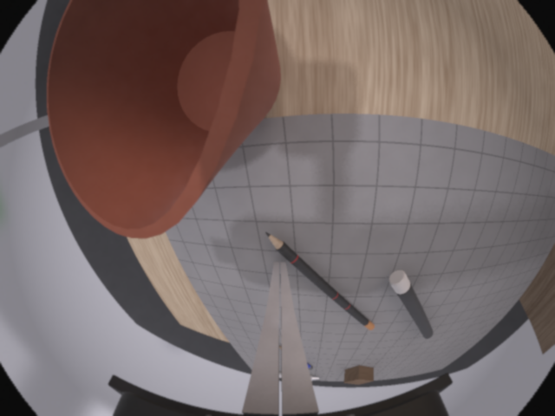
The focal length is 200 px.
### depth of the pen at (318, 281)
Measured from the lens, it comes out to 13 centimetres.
13 centimetres.

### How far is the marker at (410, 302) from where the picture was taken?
11.5 centimetres.

